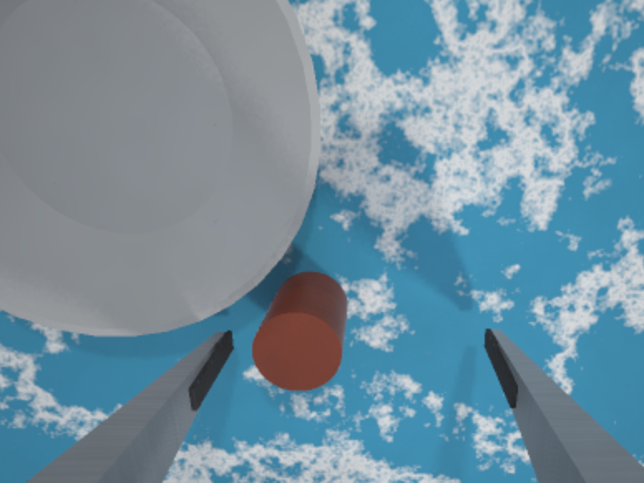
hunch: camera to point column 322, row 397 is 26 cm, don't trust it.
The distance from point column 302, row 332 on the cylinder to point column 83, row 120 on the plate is 10 cm.
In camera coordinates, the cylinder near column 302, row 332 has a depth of 14 cm.
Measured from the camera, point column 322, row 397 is 19 cm away.
